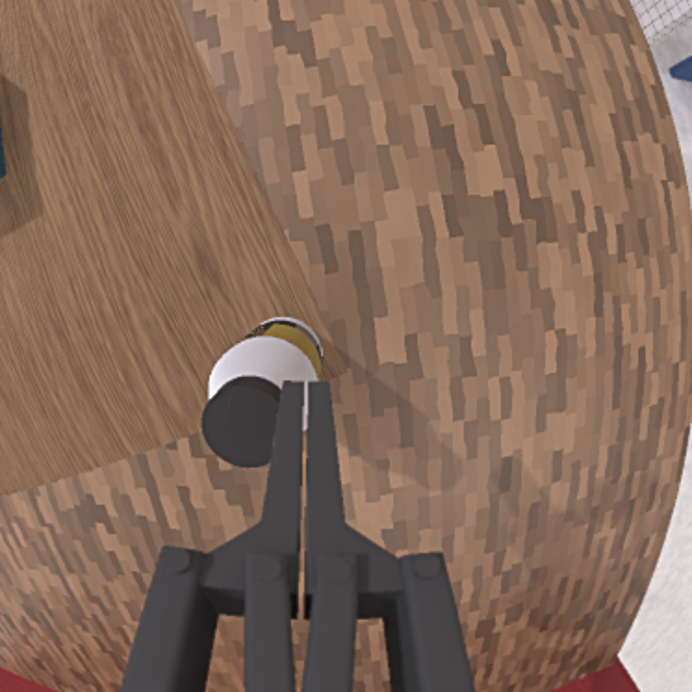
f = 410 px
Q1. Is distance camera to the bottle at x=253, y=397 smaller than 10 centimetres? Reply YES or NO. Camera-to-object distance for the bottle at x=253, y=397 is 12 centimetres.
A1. NO

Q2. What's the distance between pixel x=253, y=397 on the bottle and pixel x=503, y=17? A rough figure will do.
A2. 27 centimetres

